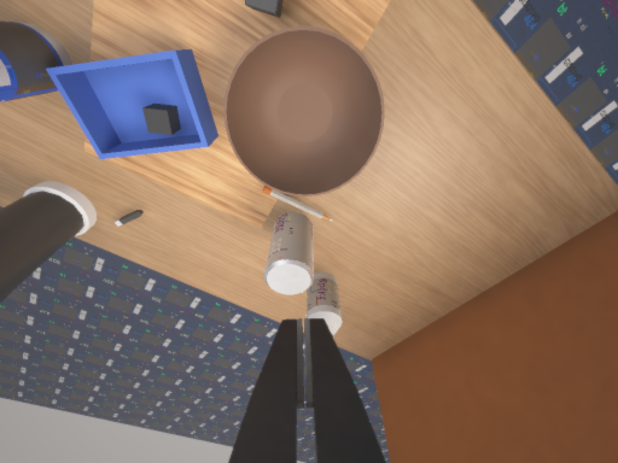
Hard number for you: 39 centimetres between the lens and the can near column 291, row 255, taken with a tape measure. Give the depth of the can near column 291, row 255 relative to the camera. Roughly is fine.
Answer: 39 centimetres
